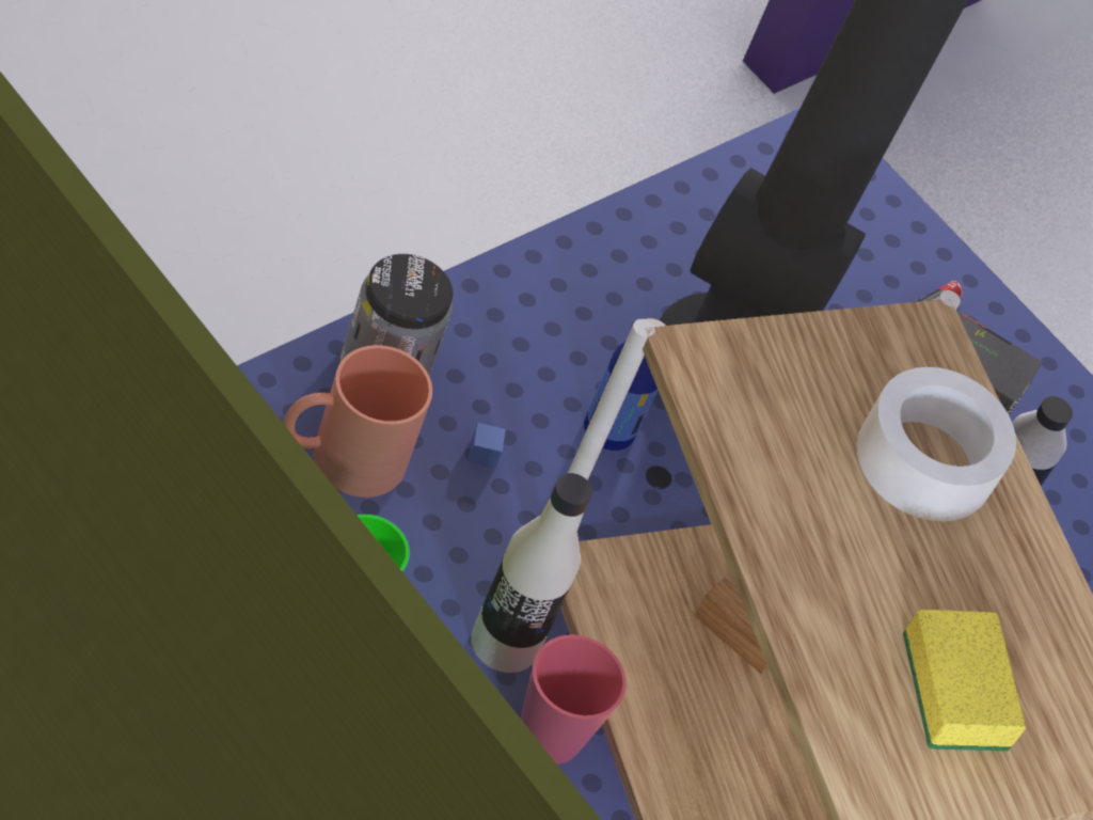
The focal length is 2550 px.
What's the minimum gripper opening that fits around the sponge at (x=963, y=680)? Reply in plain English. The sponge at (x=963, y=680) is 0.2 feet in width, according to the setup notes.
0.2 feet wide.

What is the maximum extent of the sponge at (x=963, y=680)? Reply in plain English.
0.3 feet end to end.

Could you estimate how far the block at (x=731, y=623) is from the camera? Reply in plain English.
6.2 feet from the camera.

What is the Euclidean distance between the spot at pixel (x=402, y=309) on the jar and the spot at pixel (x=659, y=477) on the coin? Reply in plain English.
I get 0.8 feet.

